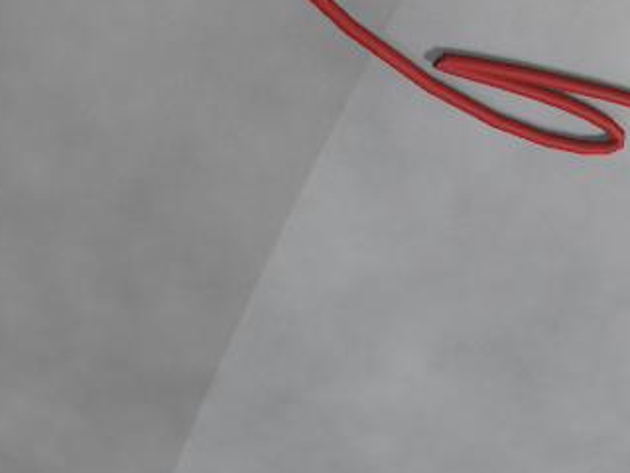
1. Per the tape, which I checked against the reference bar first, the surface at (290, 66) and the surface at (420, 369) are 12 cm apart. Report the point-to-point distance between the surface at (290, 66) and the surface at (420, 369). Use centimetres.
12 cm.
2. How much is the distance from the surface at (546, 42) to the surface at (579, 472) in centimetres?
18.8 cm.
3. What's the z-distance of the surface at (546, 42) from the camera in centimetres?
22.2 cm.
